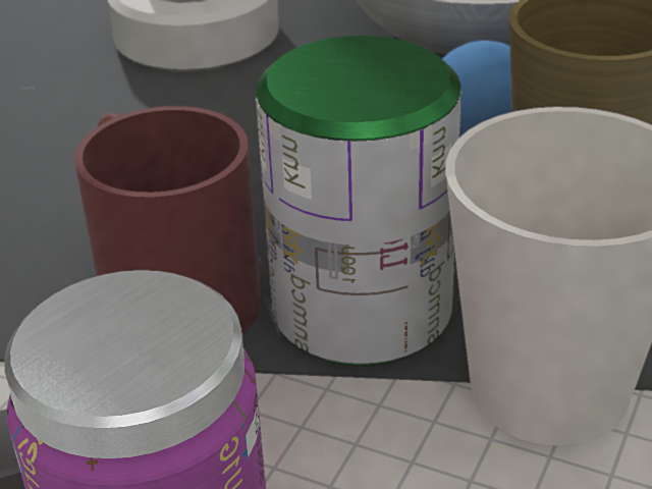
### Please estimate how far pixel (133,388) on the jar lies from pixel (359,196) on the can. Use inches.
5.2in.

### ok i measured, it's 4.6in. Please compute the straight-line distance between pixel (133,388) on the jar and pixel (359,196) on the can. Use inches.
4.6in.

